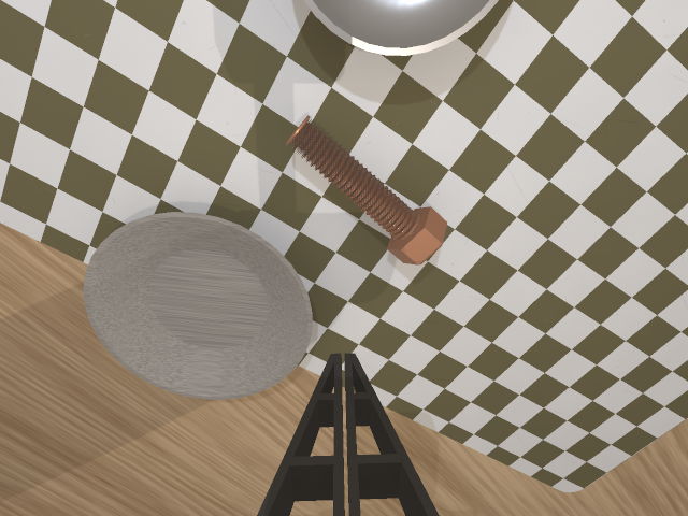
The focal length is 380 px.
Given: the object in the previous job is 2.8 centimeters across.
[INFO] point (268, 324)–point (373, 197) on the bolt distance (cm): 12.1
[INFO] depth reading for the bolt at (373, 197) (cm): 20.9
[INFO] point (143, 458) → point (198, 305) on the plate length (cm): 18.3
